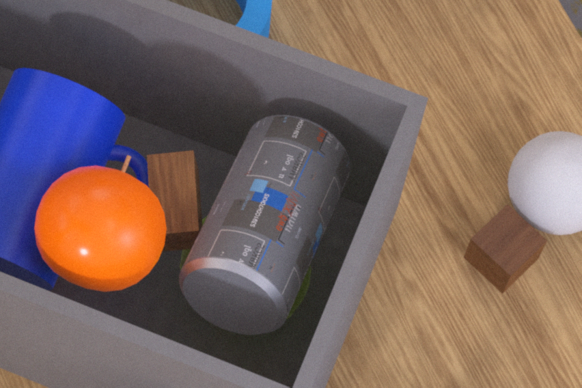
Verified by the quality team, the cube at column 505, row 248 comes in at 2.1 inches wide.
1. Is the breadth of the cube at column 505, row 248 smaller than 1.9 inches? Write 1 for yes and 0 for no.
0
